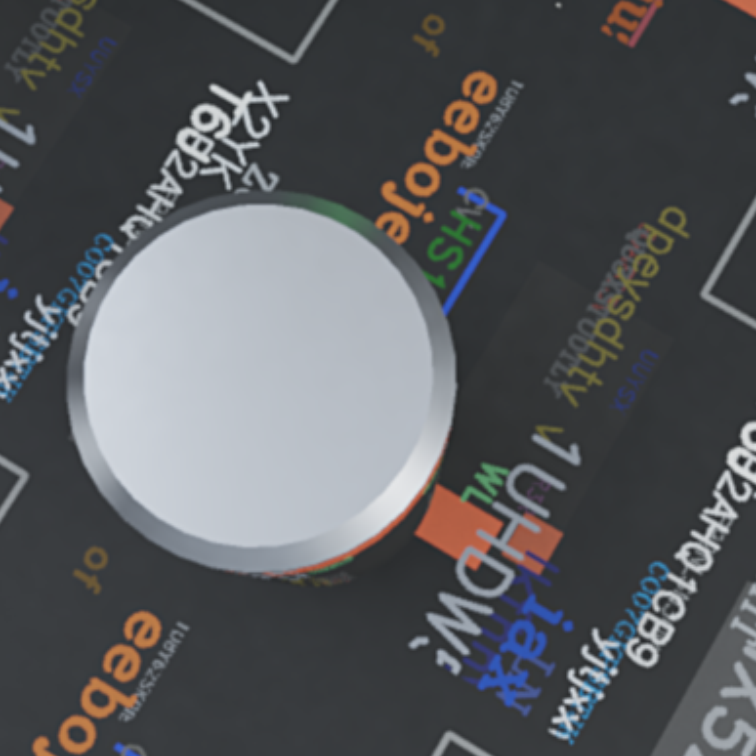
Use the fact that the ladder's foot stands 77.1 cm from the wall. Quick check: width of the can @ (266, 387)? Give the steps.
Depth: about 20.6 cm
Opposite edges: (72, 339), (450, 423)
Size in the image = sqrt((450 - 72)^2 + (423 - 339)^2) = 387 px
Focal length: about 1230 px
Physical size = depth * size in the image / focal length = 20.6 * 387 / 1230 = 6.5 cm
